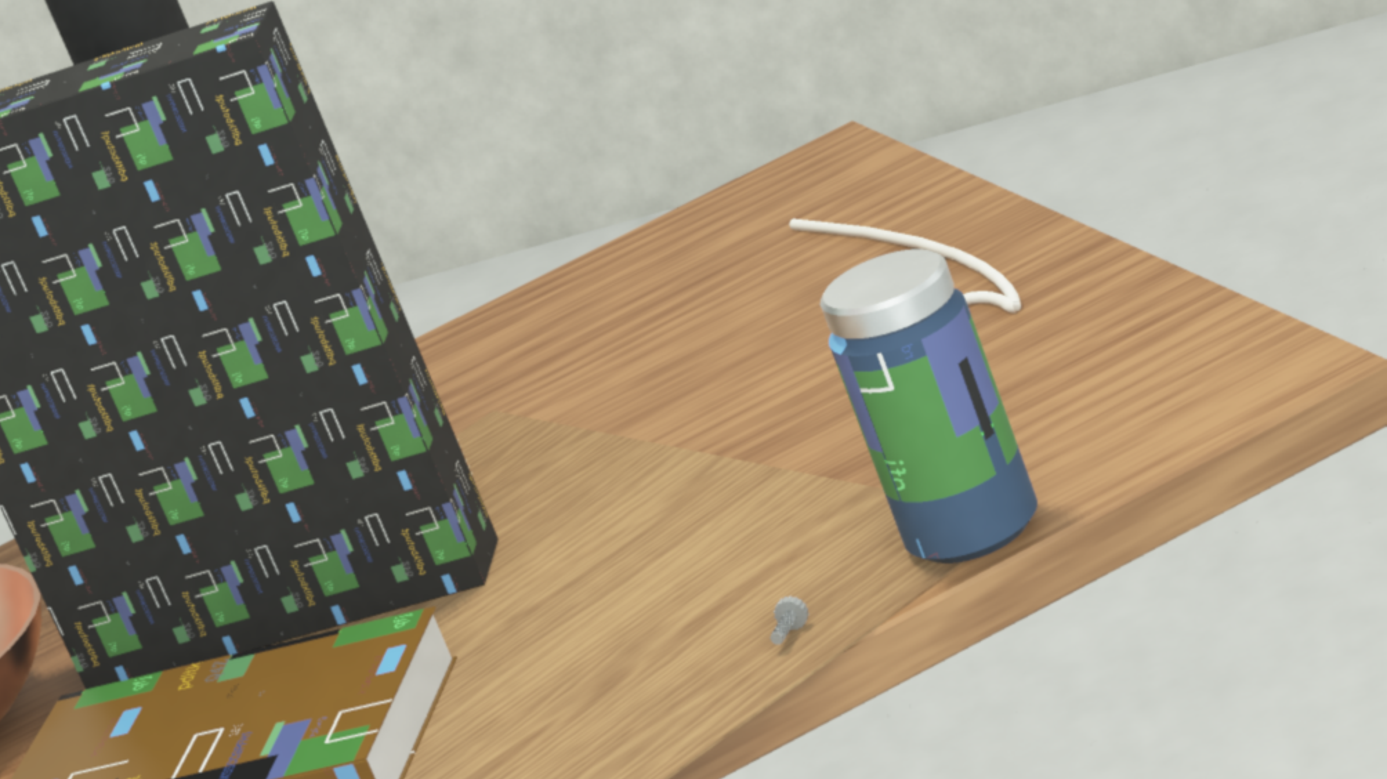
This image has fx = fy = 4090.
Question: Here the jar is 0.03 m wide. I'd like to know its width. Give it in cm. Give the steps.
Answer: Actual size ≈ 3.0 cm (from the question)
No estimate is needed, so the answer is 3.0 cm.
